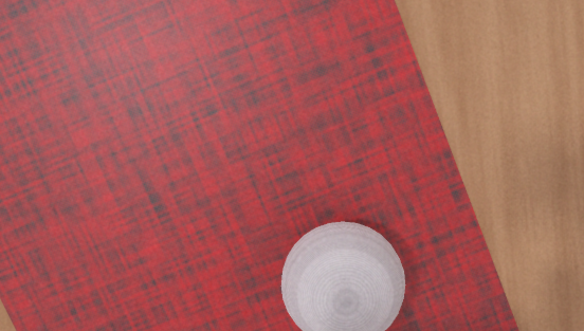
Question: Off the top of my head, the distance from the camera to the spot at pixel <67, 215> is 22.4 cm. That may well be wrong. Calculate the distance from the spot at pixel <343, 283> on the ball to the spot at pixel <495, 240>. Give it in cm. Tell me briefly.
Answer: Estimated: 9.3 centimeters.

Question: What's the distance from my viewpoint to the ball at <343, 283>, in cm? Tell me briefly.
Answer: 25.1 centimeters.

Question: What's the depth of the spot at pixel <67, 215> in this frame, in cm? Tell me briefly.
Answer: Close to 30.5 centimeters.

